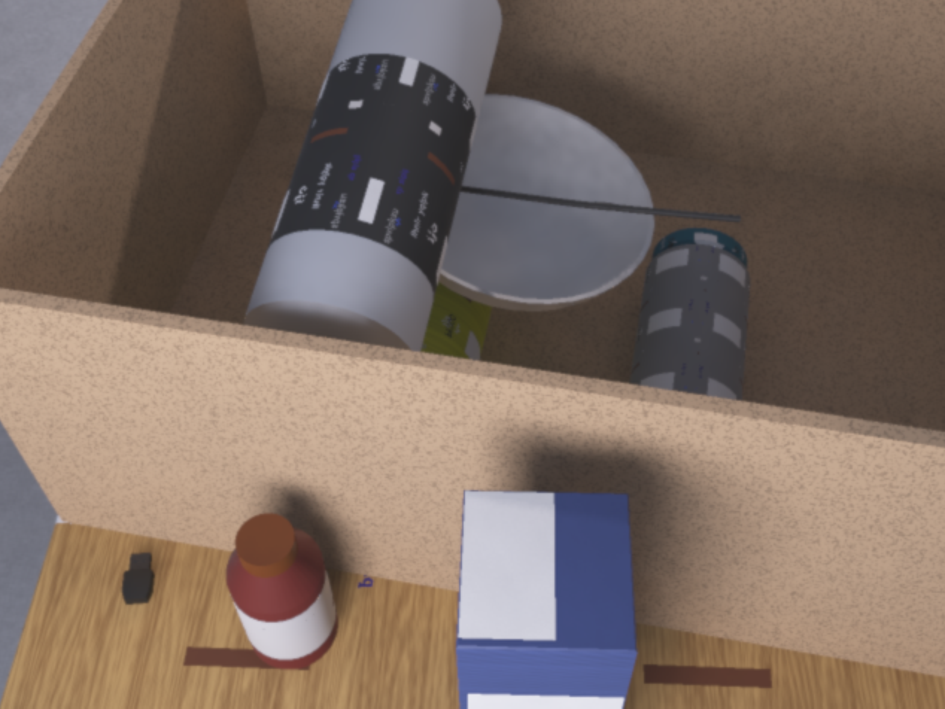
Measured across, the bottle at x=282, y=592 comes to 5 centimeters.
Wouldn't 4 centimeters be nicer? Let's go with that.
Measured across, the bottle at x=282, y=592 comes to 5 centimeters.
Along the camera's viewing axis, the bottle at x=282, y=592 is 58 centimeters out.
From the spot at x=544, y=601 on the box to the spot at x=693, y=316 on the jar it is 30 centimeters.
